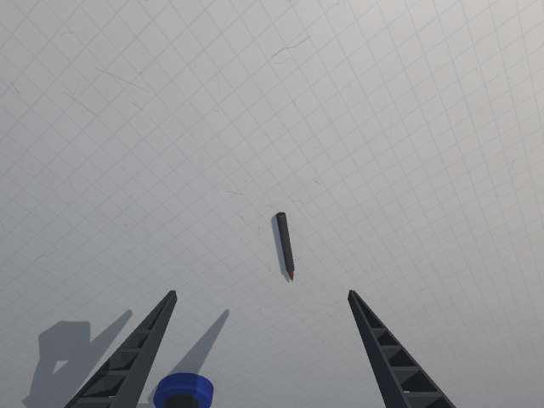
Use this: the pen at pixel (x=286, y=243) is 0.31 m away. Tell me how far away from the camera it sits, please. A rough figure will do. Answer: 0.31 m
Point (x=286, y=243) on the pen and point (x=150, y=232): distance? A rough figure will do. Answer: 0.18 m
